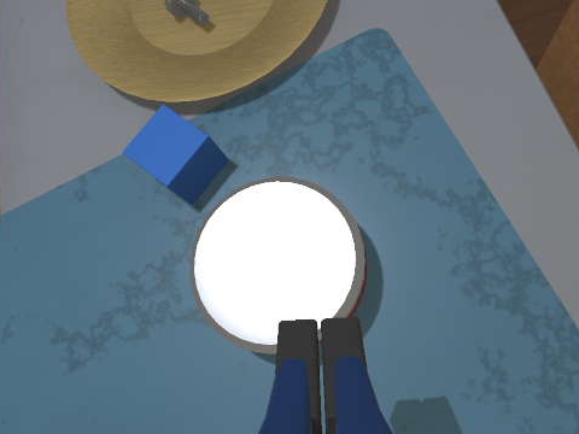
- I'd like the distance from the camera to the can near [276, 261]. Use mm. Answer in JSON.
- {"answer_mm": 220}
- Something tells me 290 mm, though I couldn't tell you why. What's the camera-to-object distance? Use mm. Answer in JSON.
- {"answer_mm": 220}
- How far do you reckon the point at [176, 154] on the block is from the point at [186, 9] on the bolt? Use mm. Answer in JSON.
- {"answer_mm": 106}
